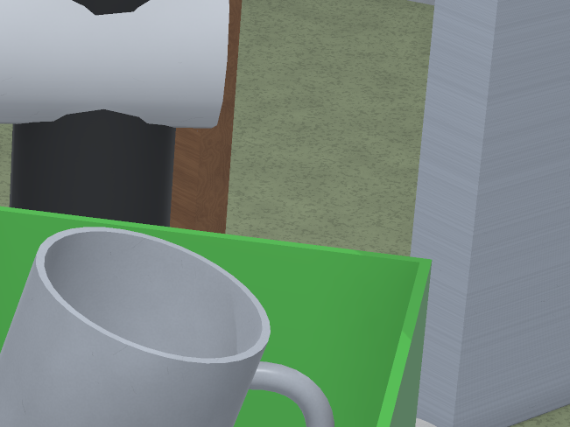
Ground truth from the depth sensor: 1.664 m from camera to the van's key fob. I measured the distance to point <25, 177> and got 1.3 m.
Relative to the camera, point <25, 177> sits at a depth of 1.3 m.
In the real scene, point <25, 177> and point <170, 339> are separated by 0.233 m, point to point.
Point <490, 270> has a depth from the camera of 3.303 m.
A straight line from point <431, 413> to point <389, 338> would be 2.246 m long.
